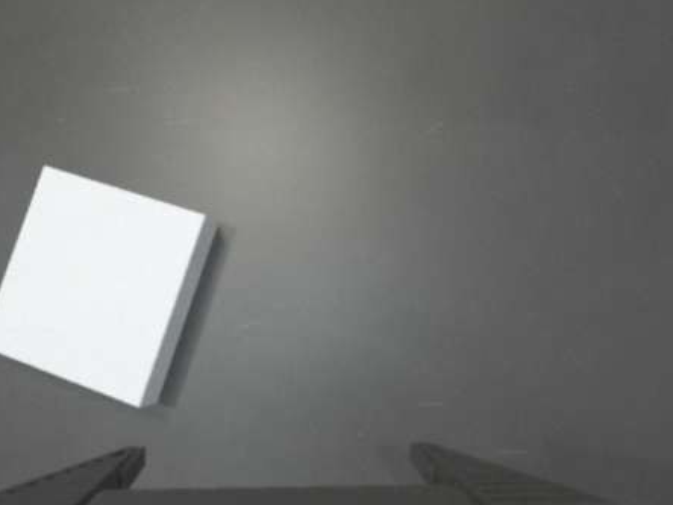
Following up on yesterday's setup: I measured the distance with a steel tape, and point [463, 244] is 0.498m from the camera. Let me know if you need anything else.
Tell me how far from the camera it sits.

0.498m

